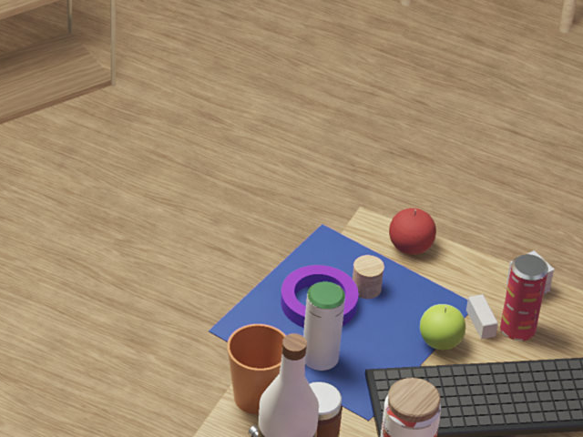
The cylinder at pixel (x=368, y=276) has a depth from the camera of 2.9 meters.
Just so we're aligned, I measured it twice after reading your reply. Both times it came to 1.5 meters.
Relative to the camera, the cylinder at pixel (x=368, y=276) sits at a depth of 1.5 meters.
